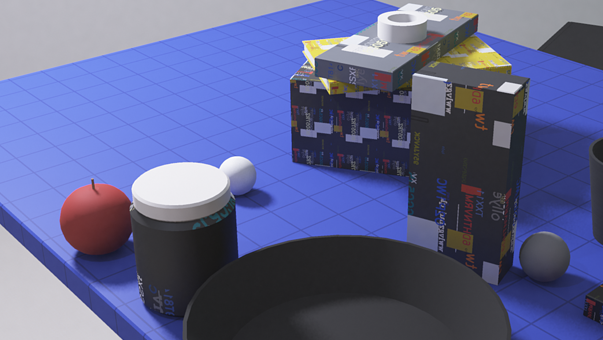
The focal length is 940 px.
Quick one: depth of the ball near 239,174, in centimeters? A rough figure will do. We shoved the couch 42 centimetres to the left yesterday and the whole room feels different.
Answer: 94
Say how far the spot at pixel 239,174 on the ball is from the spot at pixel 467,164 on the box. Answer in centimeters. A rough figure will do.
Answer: 26
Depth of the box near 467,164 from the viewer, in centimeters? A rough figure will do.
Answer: 77
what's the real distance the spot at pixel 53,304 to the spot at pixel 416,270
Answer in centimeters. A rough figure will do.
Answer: 186
